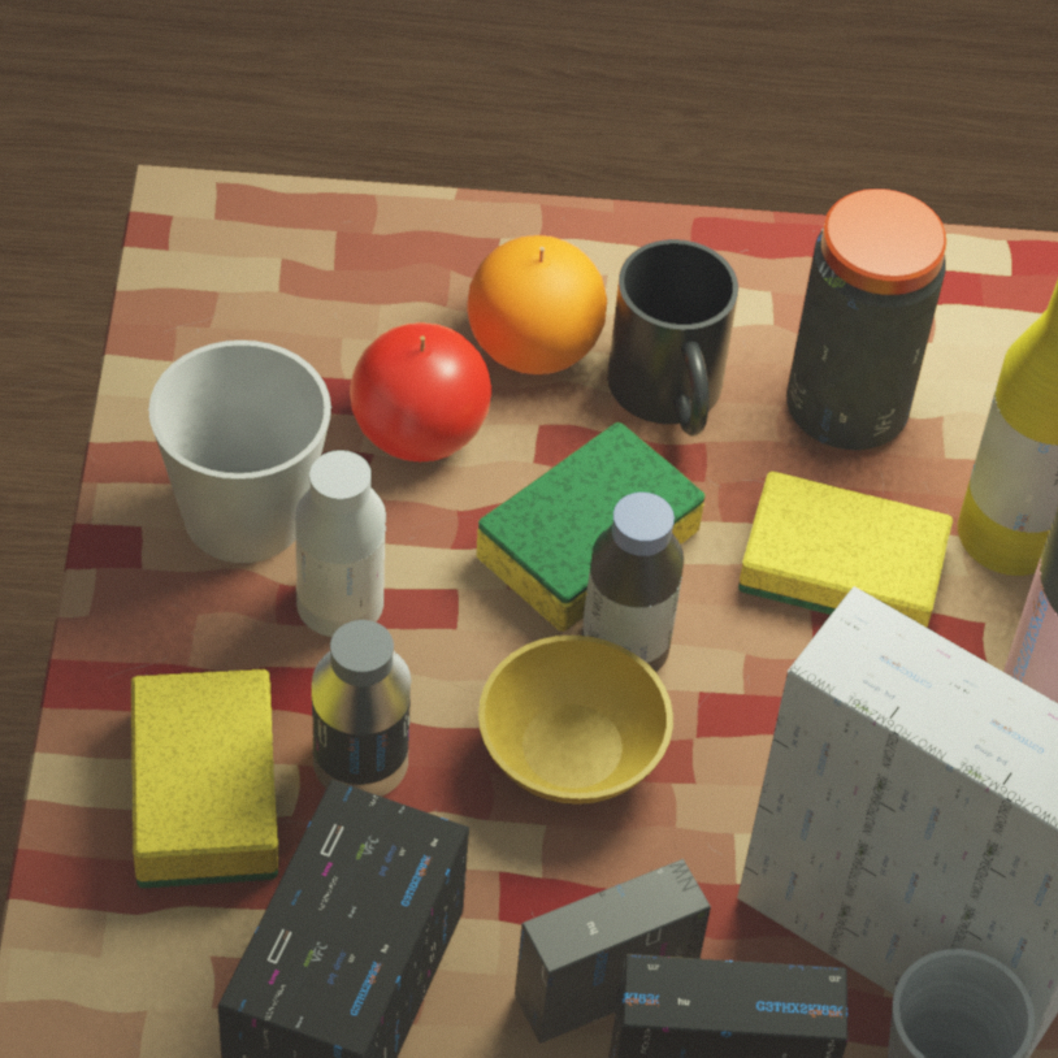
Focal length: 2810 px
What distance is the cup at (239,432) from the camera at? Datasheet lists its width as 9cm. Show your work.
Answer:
Real span ≈ 9.0 cm, as given
Endpoints: (168, 475), (328, 422)
Span in the image = sqrt((328 - 168)^2 + (475 - 422)^2) = 169 px
Depth = focal length * real span / span in the image = 2810 * 9.0 / 169 = 149.6 cm
